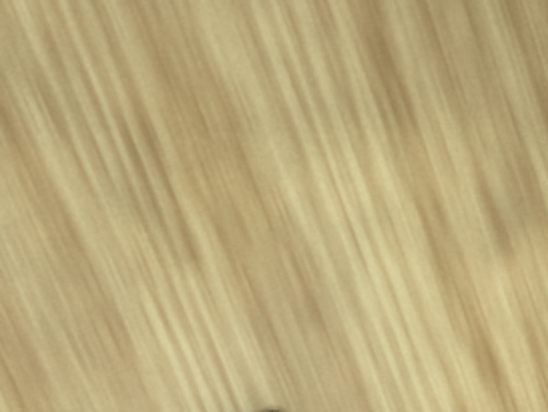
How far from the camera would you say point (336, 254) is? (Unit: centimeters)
19.2
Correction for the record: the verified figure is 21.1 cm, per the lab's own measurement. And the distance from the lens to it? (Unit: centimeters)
21.1
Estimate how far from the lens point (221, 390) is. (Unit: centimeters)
21.5
